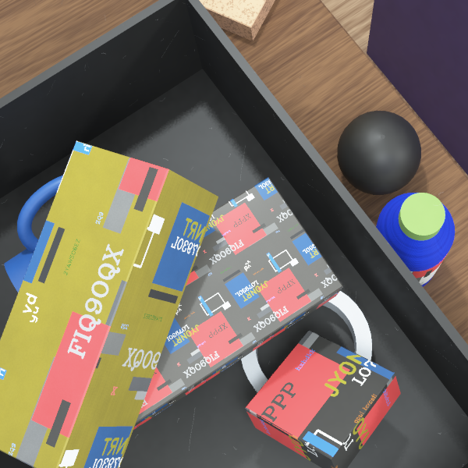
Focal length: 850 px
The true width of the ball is 6.4 cm.
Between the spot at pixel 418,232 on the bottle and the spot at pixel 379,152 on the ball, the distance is 10 cm.
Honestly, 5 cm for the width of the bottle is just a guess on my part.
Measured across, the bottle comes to 4.8 cm.
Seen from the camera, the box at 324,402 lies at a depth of 58.5 cm.
